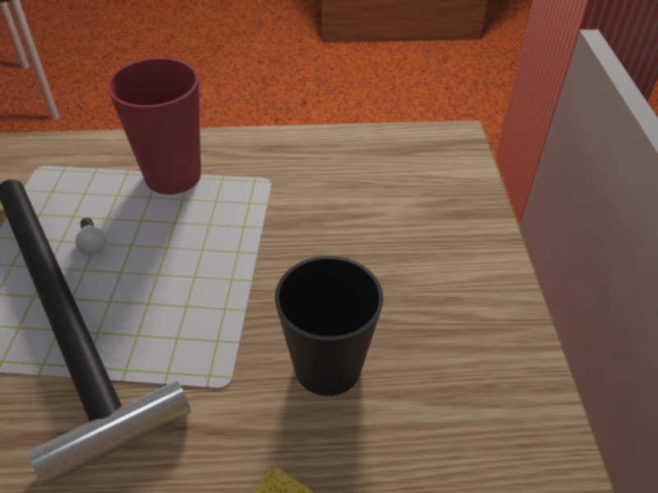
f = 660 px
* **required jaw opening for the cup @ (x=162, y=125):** 2.9in
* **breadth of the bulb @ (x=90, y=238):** 1in
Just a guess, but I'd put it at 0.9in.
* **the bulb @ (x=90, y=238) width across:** 1in
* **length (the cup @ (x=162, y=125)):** 5.2in
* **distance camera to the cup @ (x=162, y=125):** 23.7in
